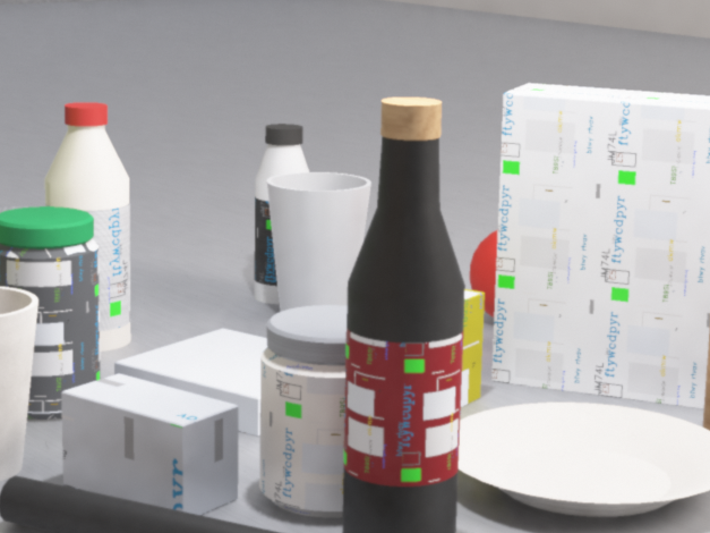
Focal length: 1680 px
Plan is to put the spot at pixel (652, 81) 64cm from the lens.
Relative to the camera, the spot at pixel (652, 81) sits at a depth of 288cm.
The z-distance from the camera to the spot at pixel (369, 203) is 176.5cm.
